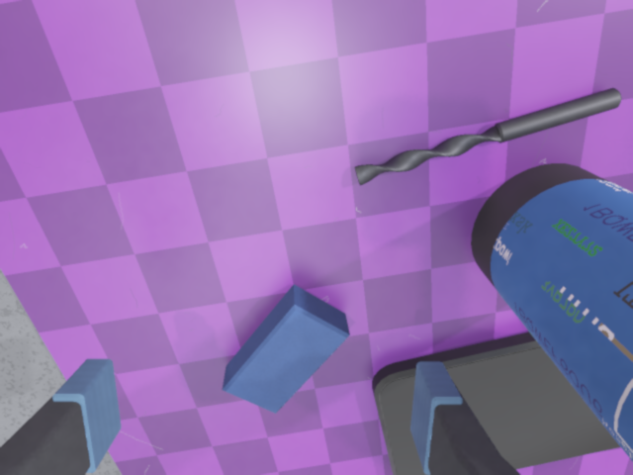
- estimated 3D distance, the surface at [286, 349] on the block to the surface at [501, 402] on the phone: 9.2 centimetres
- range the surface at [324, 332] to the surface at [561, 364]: 6.6 centimetres
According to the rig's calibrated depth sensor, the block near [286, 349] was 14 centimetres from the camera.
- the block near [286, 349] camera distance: 14 centimetres
